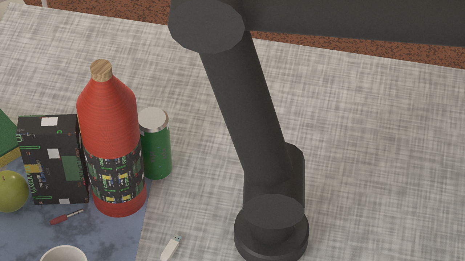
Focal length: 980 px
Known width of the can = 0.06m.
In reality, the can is 0.06m wide.
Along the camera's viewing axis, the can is 2.02m out.
